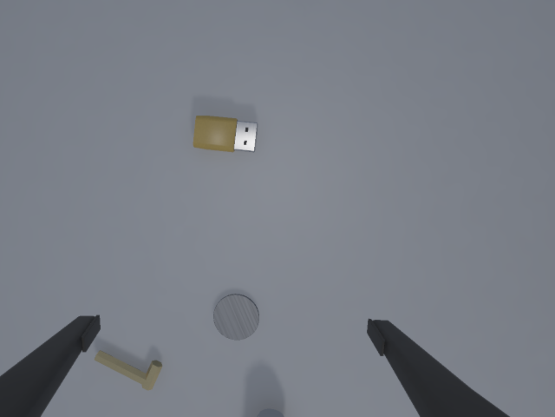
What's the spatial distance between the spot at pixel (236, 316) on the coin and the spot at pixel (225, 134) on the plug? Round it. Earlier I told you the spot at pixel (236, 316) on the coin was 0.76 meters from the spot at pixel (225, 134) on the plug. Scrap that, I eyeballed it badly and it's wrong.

~0.1 meters

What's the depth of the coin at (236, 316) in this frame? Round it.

~0.23 meters

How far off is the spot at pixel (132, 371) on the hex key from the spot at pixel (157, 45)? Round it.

~0.18 meters

